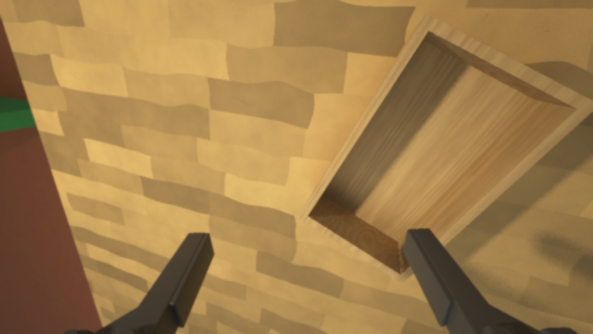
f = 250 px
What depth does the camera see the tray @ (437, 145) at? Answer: approx. 0.176 m
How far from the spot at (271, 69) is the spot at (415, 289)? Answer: approx. 0.229 m
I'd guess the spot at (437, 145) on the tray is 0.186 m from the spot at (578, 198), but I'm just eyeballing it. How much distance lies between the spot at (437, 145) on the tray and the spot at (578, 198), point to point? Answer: approx. 0.093 m
